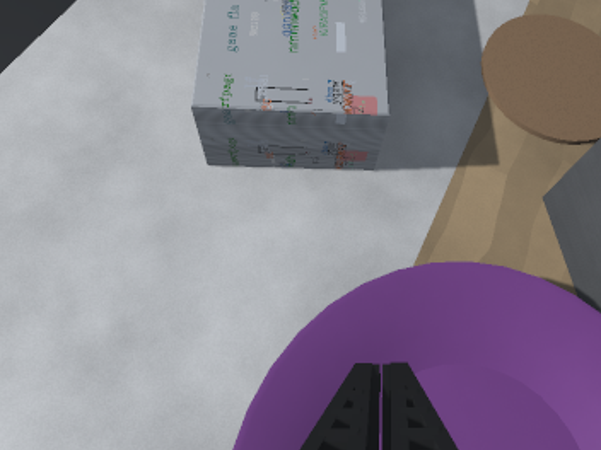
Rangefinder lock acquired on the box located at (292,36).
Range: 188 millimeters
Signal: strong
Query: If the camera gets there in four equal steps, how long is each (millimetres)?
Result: 47 millimeters
